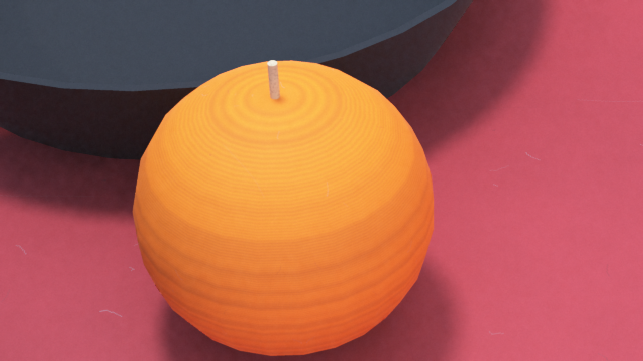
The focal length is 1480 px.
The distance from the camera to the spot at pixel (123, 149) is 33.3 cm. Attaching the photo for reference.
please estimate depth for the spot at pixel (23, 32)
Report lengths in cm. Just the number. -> 37.6
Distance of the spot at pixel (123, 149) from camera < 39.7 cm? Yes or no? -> Yes.
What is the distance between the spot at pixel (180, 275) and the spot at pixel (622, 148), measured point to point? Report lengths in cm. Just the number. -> 11.9
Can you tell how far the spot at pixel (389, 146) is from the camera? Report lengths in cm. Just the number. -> 26.5
